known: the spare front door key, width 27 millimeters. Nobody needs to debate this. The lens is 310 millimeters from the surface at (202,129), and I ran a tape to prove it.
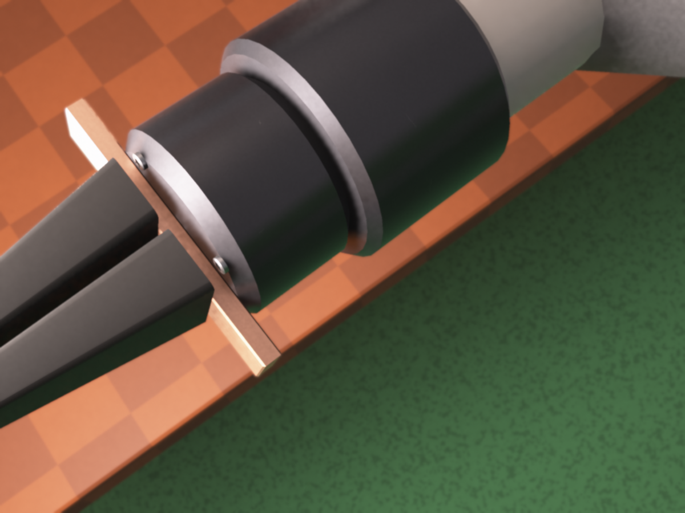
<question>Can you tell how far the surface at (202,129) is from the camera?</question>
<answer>310 millimeters</answer>
